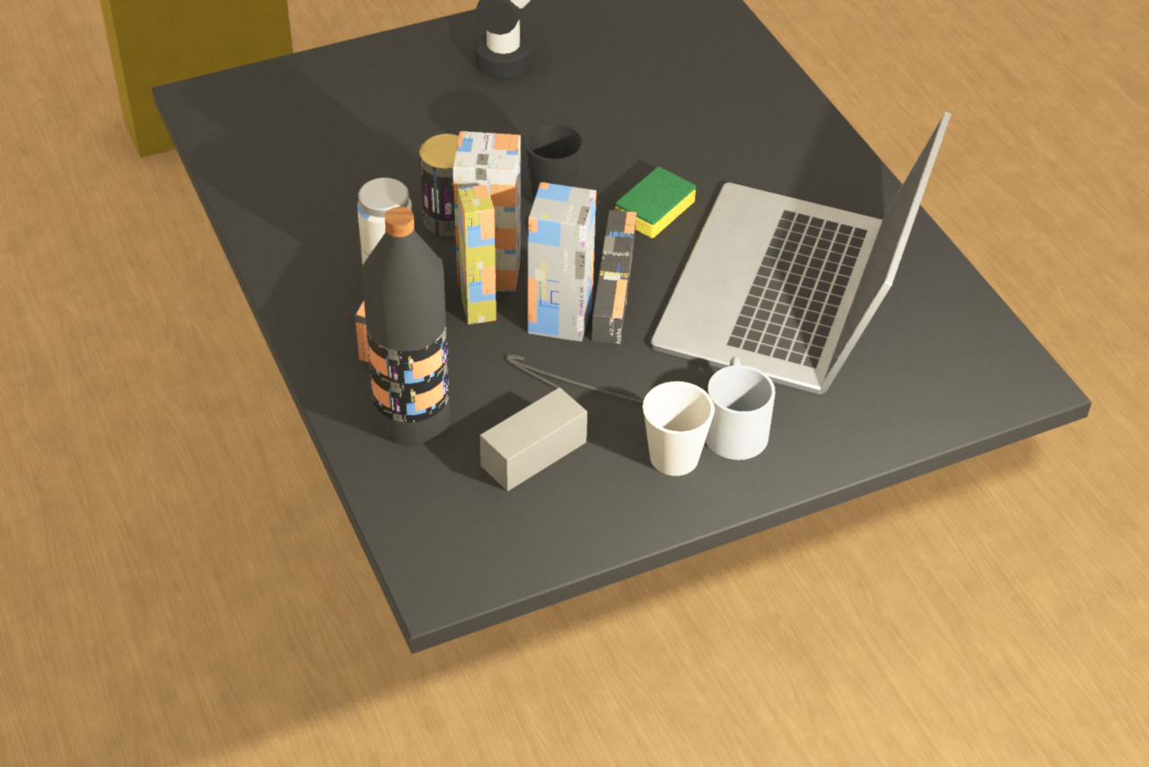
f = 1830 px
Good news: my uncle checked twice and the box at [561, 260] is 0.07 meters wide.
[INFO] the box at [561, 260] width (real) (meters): 0.07
